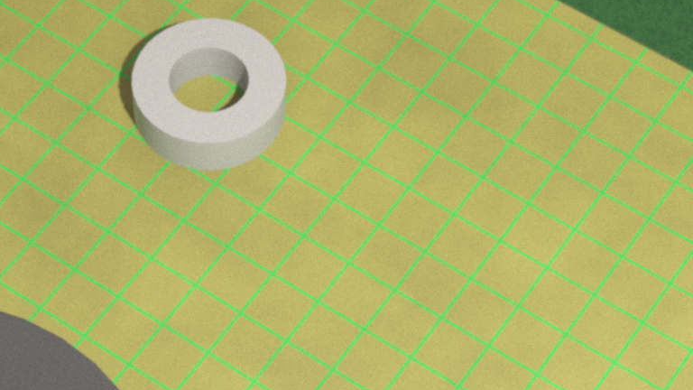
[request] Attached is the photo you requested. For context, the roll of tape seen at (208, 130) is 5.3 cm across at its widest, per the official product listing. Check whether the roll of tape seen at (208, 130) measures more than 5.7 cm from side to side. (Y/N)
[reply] N
